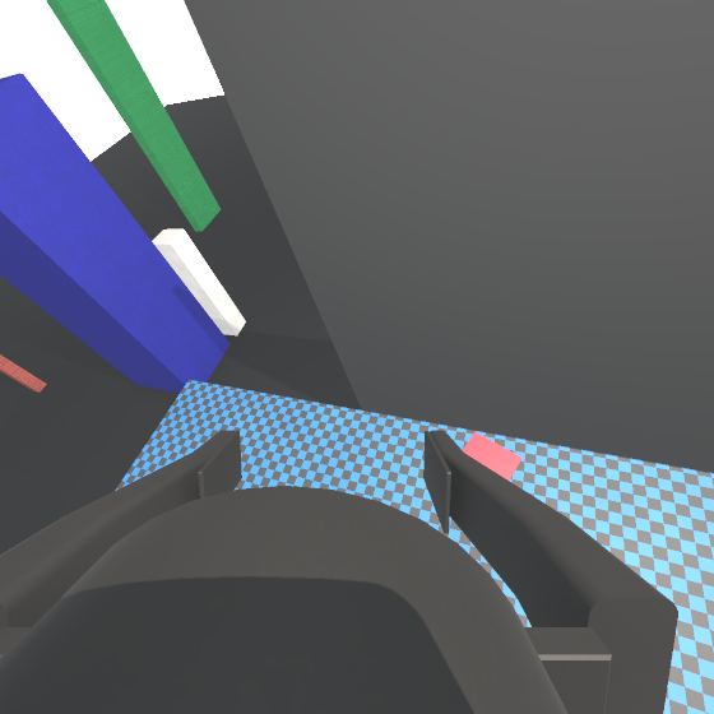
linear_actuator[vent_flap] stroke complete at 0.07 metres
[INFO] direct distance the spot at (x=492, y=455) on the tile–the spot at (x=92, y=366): 2.18 metres.
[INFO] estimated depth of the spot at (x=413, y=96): 0.475 metres.
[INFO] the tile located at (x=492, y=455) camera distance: 0.367 metres.
